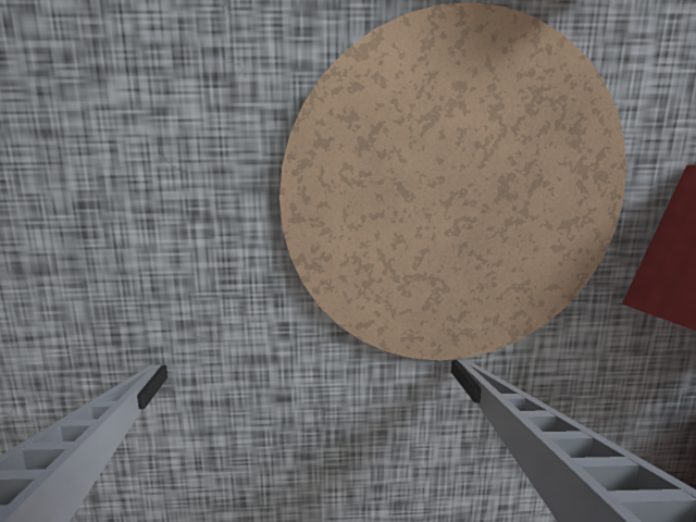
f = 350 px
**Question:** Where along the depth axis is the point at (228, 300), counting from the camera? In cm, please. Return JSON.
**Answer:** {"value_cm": 10}

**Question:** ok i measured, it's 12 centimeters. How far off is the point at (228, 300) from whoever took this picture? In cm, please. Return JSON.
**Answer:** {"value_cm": 12}

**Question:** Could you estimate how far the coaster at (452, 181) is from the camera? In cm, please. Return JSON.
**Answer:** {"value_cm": 12}

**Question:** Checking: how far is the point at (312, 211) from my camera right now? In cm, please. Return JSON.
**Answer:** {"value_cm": 11}

